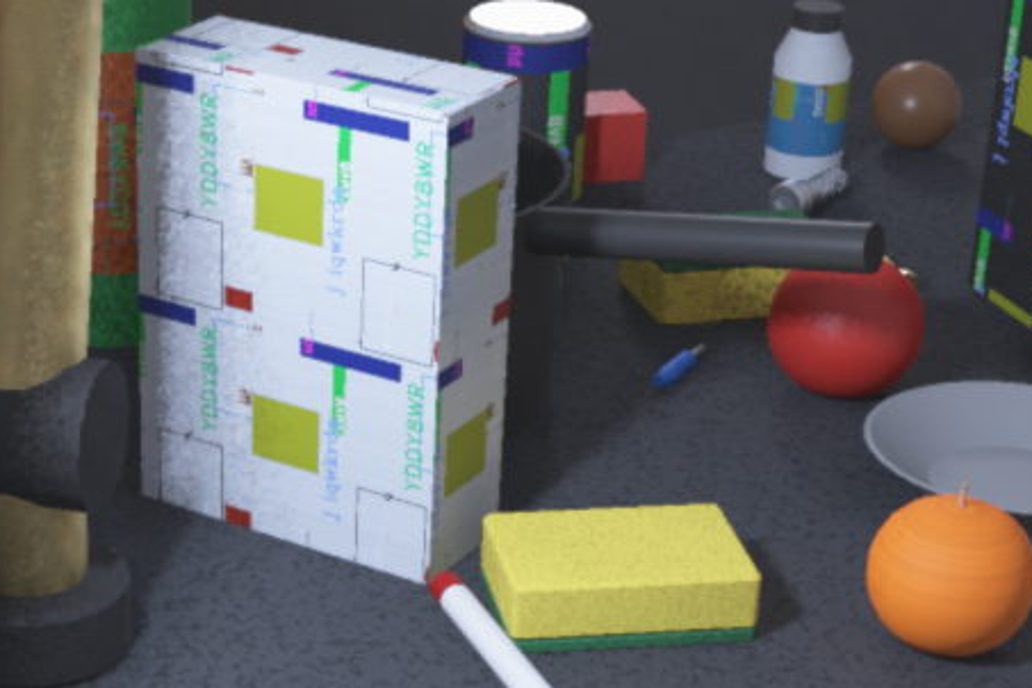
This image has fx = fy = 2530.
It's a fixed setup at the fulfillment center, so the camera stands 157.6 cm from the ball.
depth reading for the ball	157.6 cm
